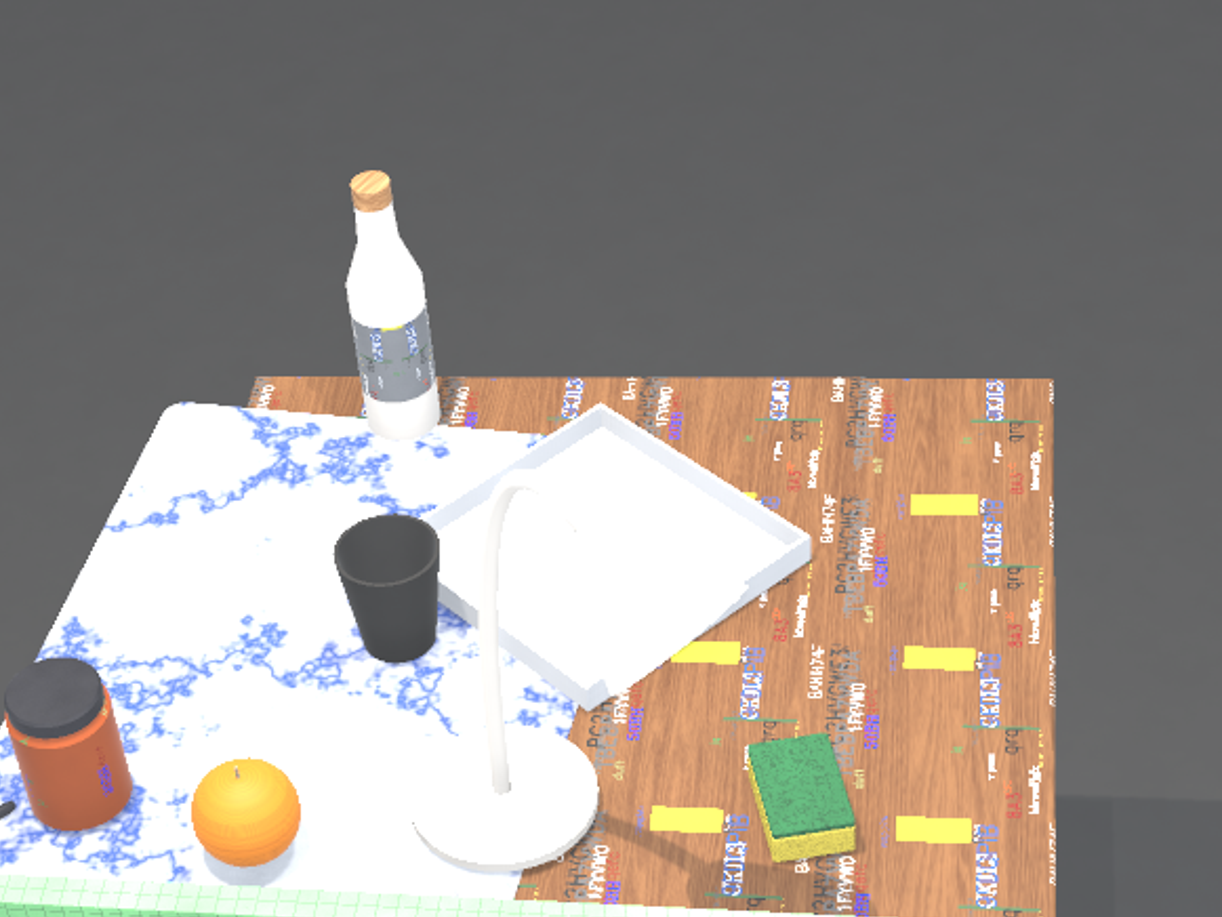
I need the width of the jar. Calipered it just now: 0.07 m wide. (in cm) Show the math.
Real size = 7.0 cm (your figure)
So the width is 7.0 cm.
